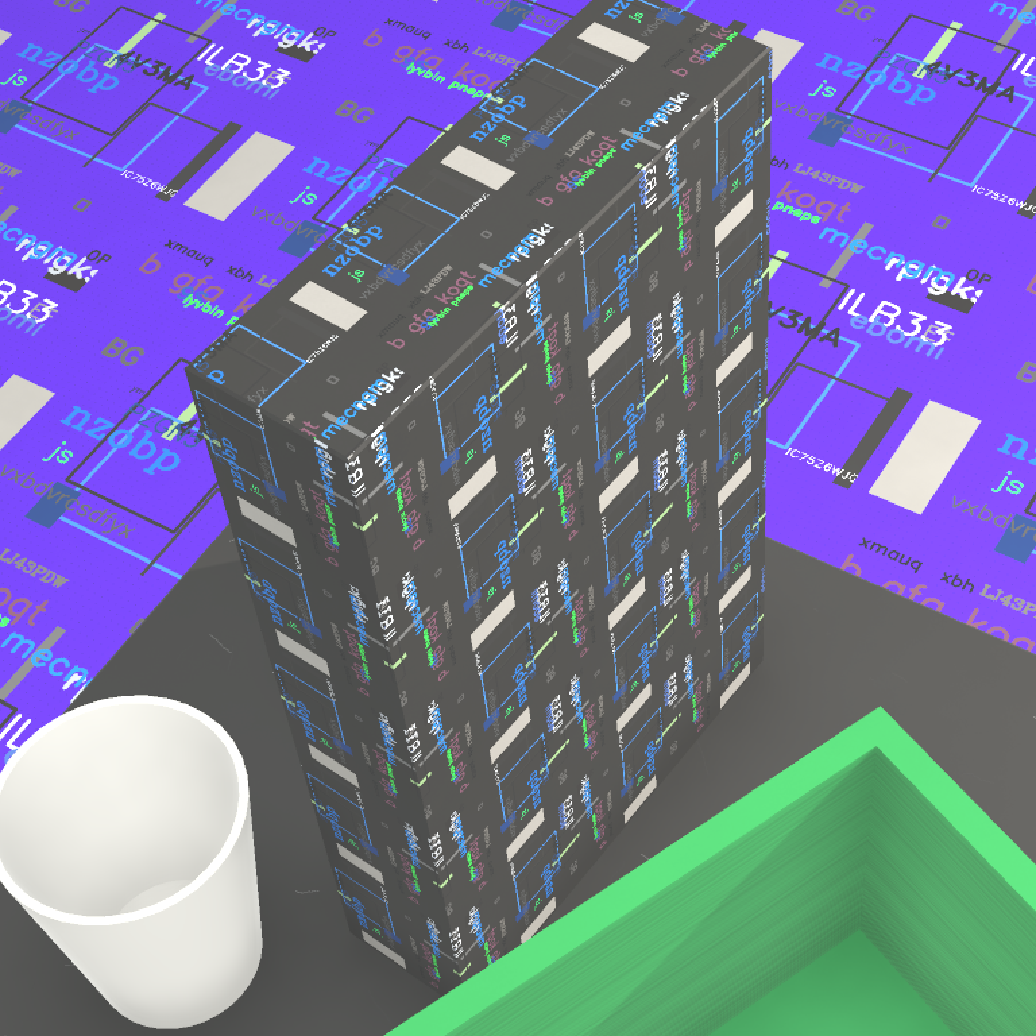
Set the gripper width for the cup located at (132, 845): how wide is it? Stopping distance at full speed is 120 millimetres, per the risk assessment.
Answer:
79 millimetres.
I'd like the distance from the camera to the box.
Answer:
589 millimetres.
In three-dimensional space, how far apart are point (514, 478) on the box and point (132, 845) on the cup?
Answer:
252 millimetres.
